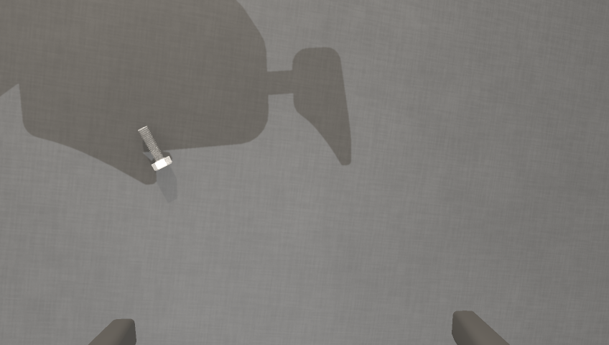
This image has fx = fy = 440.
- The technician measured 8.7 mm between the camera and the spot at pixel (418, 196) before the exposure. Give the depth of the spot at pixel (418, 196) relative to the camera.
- That 8.7 mm doesn't fit this picture. I'd estimate 239 mm.
